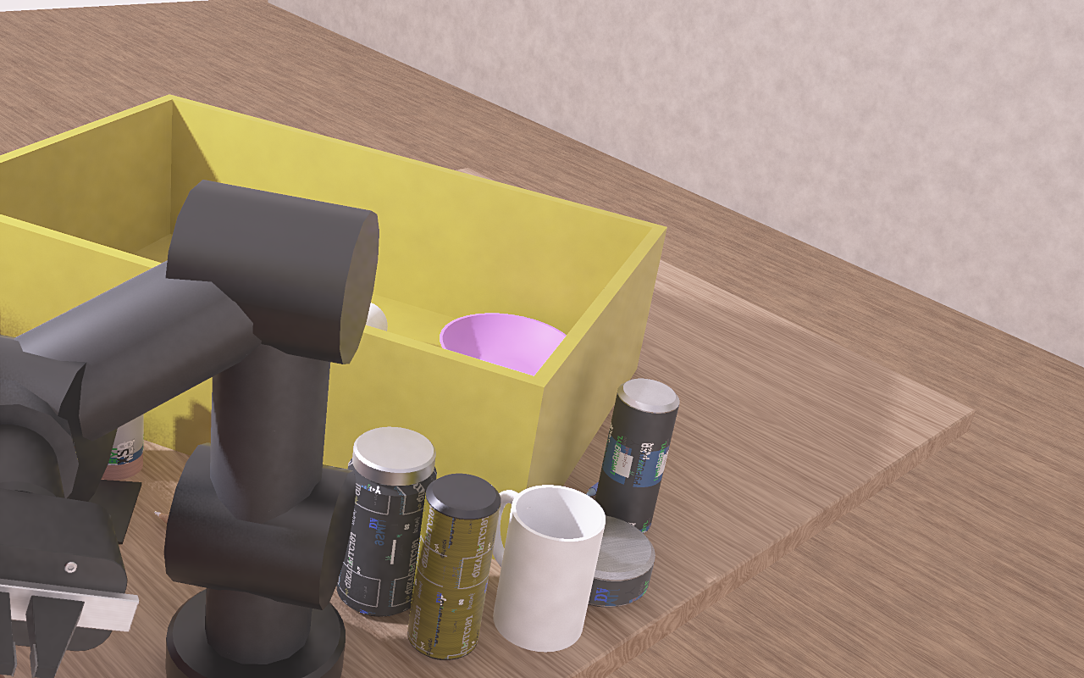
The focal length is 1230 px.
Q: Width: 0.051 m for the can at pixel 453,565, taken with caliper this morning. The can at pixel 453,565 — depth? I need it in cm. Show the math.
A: True size ≈ 5.1 cm (given)
Opposite edges: (416, 561), (488, 572)
Size in the image = sqrt((488 - 416)^2 + (572 - 561)^2) = 73 px
Depth = focal length * true size / size in the image = 1230 * 5.1 / 73 = 85.9 cm
